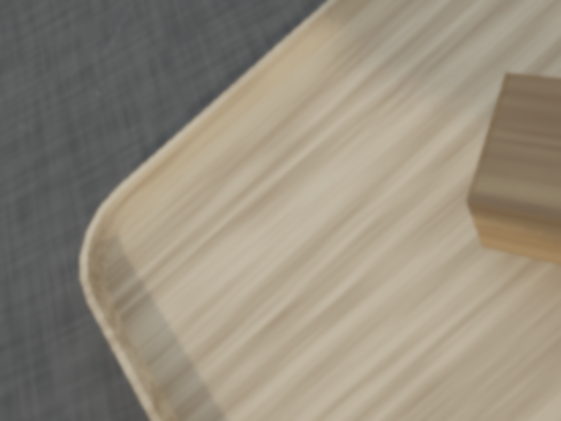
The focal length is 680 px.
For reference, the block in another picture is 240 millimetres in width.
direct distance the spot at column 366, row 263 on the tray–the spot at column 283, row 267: 21 millimetres
